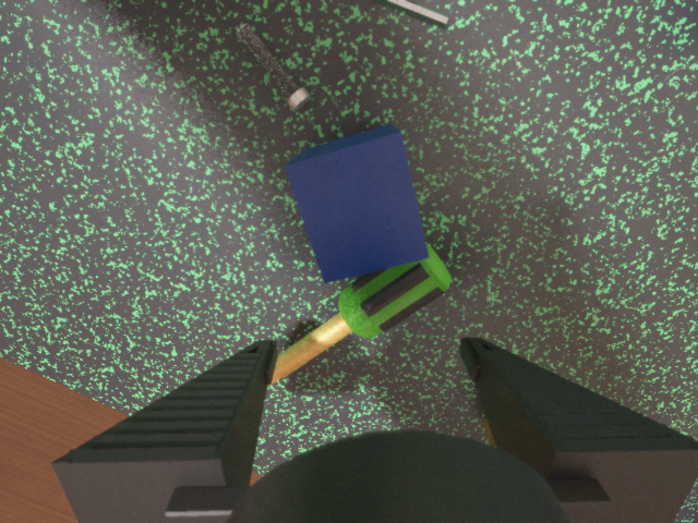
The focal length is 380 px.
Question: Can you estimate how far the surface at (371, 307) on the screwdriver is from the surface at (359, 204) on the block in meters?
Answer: 0.047 m

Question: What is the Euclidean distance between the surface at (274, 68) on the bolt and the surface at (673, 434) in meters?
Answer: 0.148 m

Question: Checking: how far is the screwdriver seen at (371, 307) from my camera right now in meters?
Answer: 0.138 m

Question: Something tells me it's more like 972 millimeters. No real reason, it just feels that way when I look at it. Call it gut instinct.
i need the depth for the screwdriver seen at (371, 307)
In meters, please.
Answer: 0.138 m

